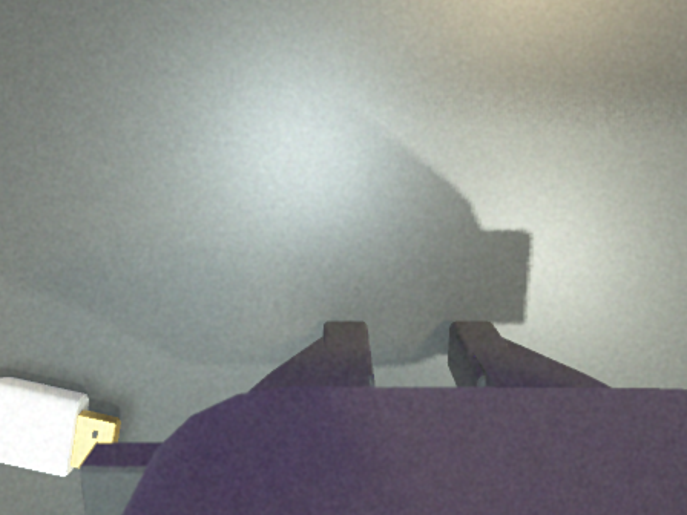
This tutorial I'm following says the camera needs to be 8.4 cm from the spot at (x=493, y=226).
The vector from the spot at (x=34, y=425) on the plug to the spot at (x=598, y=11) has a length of 15.1 cm.
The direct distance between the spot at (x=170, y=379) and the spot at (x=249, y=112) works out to 6.6 cm.
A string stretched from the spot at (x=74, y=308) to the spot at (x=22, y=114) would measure 4.4 cm.
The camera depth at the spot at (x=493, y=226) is 12.3 cm.
